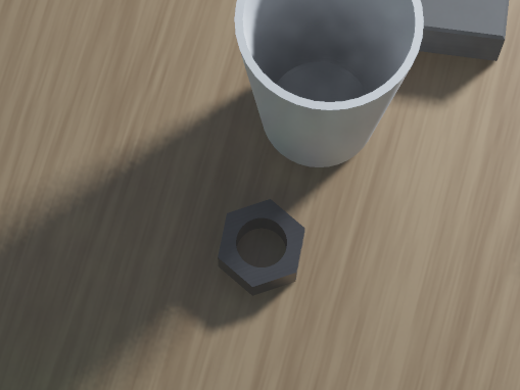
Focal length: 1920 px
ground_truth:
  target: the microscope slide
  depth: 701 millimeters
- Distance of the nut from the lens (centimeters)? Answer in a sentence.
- The depth is 77.3 cm.
